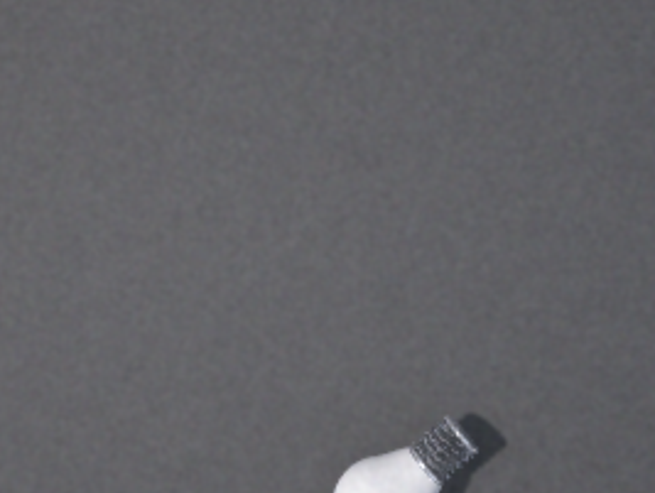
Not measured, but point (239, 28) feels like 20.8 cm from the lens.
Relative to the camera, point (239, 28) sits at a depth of 18.3 cm.
